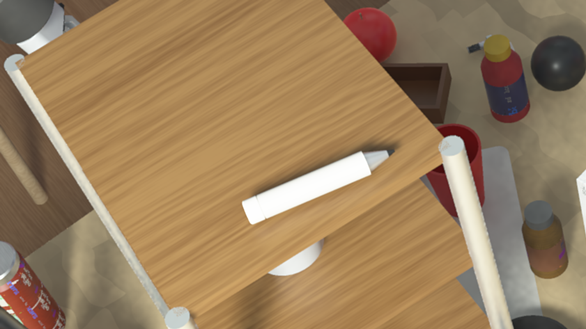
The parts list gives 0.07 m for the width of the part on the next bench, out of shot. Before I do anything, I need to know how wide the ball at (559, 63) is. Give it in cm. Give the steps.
Distance from the camera ~ 177.8 cm
Edges: (533, 76), (583, 50)
Apparent span = sqrt((583 - 533)**2 + (76 - 50)**2) = 56 px
Focal length ~ 1520 px
True span = distance from the camera * apparent span / focal length = 177.8 * 56 / 1520 = 6.6 cm
